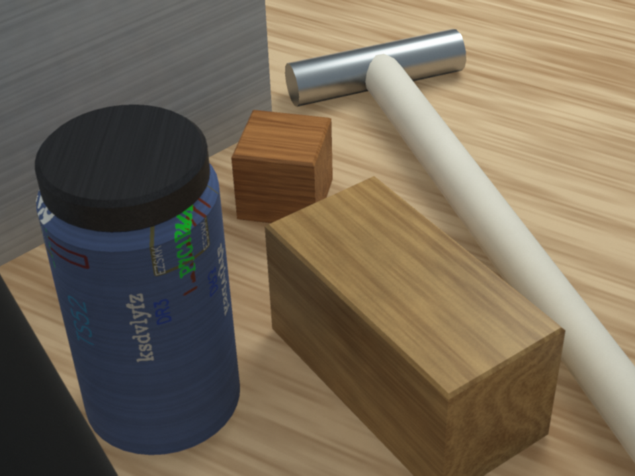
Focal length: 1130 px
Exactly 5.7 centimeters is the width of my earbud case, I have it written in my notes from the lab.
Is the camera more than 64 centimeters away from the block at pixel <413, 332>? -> No
